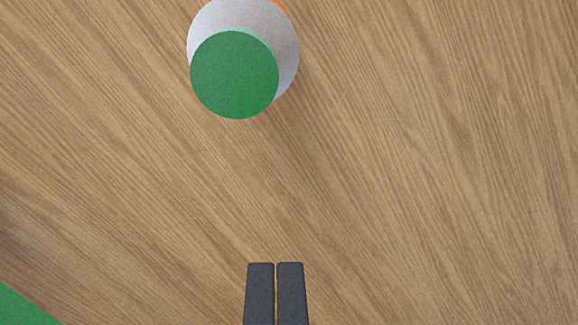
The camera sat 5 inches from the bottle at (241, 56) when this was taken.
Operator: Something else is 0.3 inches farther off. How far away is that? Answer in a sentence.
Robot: It works out to 5.3 inches.
